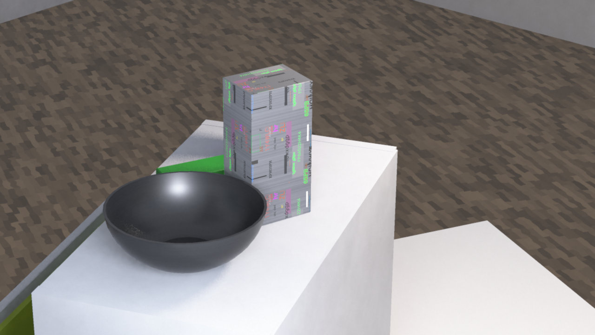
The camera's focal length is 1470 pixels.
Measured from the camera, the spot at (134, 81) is 5.02 m away.
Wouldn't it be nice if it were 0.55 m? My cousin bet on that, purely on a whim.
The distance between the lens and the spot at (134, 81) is 5.02 m.
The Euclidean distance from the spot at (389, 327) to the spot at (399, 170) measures 2.42 m.
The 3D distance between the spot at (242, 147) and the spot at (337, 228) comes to 0.14 m.
